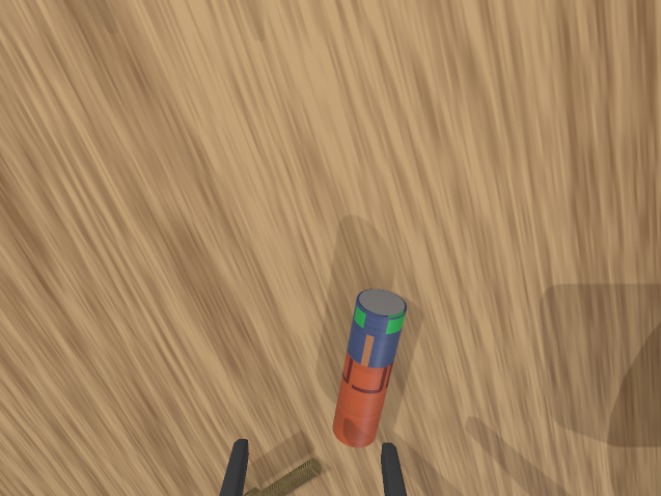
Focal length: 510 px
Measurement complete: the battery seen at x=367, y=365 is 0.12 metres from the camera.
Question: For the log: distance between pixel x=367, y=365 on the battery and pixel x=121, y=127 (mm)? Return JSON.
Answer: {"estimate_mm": 76}

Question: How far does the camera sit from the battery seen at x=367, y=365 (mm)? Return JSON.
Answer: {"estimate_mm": 120}

